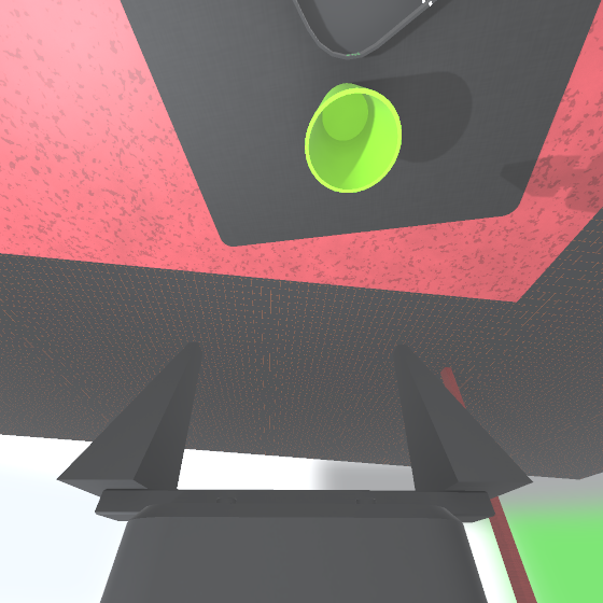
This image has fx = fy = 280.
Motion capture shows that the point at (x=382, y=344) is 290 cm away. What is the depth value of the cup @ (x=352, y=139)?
Around 42.4 cm
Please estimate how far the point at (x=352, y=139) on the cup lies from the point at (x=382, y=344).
Around 267.5 cm
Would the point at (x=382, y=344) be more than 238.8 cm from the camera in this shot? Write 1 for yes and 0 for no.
1
